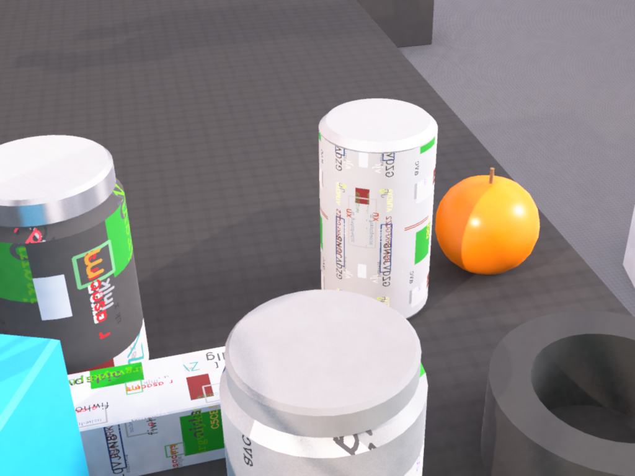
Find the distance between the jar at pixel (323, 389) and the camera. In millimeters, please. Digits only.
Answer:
334
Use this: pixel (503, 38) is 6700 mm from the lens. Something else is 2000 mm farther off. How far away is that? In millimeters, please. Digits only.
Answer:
8700
